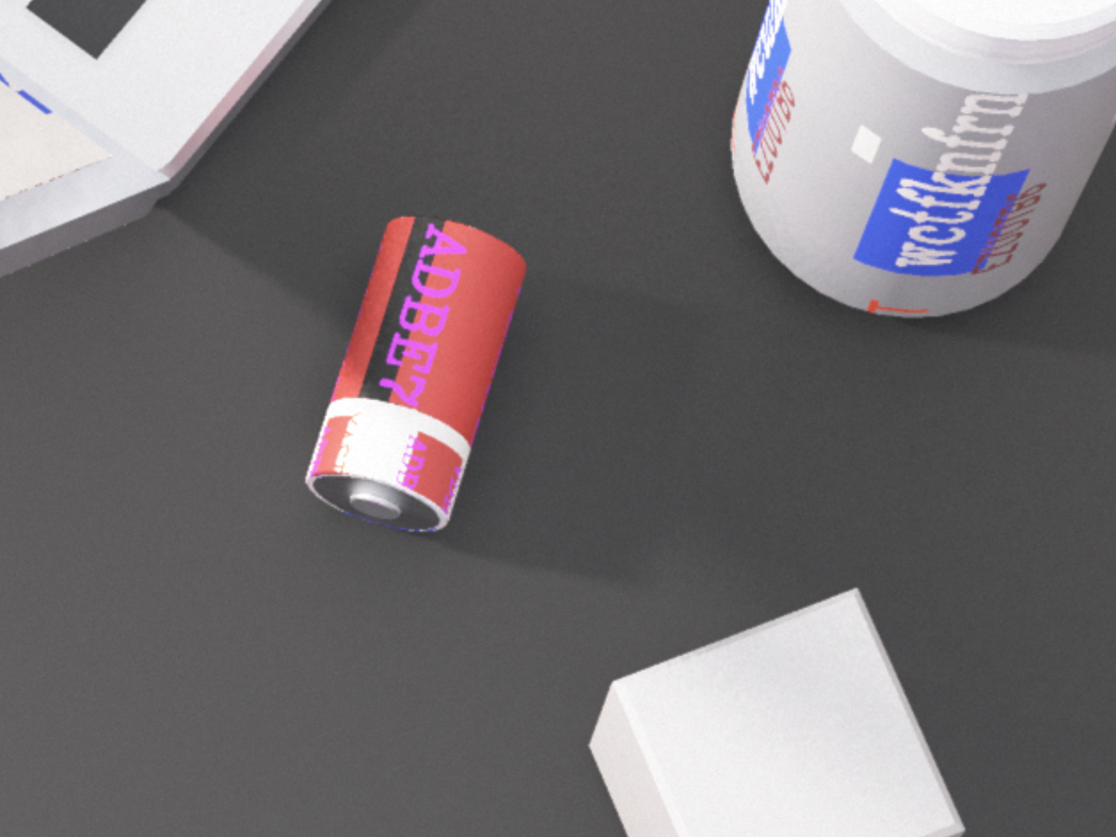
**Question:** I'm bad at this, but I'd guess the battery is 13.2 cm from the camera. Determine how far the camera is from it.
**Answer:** 108 cm

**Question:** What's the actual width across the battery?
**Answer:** 2.6 cm

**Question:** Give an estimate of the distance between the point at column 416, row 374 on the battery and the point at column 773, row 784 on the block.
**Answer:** 10 cm

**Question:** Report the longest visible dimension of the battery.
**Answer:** 5.4 cm

